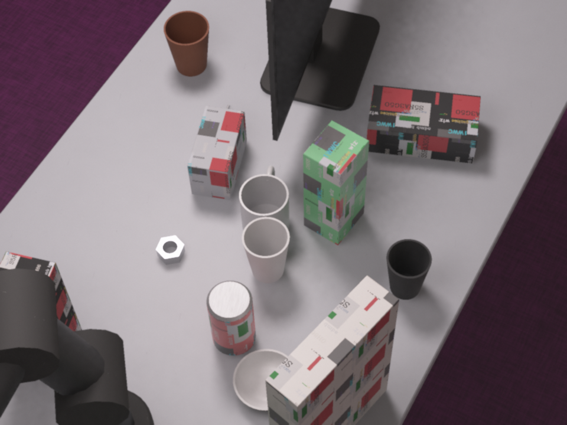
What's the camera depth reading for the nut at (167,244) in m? 1.77 m
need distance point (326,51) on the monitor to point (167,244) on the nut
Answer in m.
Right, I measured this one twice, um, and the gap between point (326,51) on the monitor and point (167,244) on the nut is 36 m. It looks closer to 0.47 m, so I'd double-check that 36 m.
